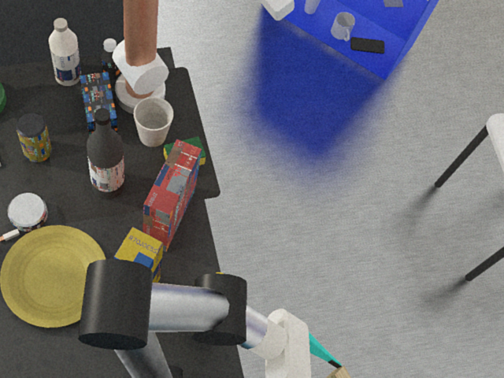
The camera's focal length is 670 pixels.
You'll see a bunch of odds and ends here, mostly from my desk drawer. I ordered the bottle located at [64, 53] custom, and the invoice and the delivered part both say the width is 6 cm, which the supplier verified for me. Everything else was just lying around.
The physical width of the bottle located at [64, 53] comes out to 6 cm.
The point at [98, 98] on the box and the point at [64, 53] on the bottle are 12 cm apart.
